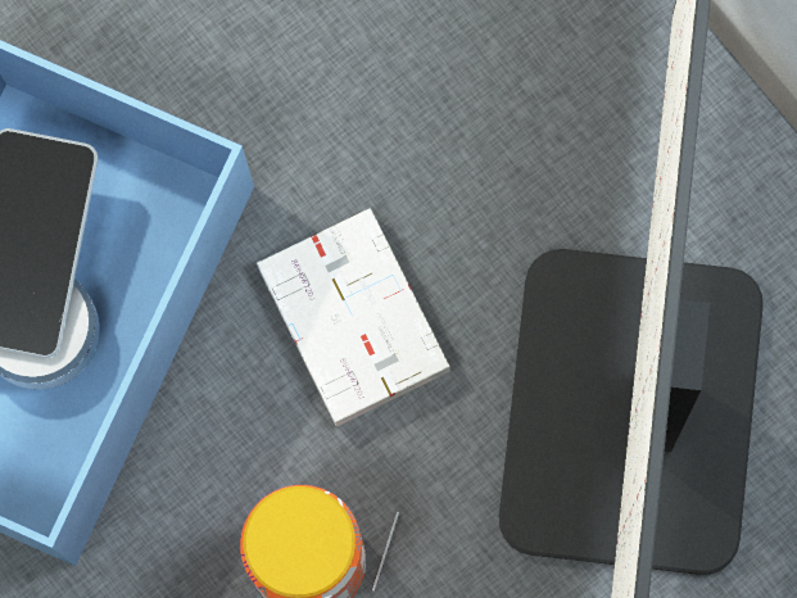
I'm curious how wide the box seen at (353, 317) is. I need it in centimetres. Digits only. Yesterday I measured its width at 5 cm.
5
